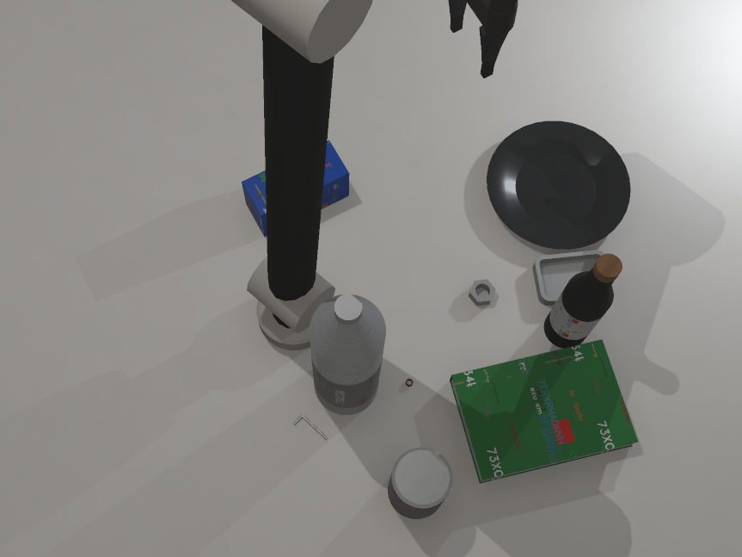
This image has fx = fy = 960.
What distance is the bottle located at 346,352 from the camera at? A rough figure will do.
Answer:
approx. 106 cm
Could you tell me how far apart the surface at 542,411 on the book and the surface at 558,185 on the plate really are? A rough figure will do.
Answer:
approx. 35 cm
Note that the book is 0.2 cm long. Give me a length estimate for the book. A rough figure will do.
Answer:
0.2 cm can't be right. It looks like about 22 cm.
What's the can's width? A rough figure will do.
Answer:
approx. 7 cm
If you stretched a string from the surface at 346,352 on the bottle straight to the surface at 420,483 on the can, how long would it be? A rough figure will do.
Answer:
approx. 21 cm
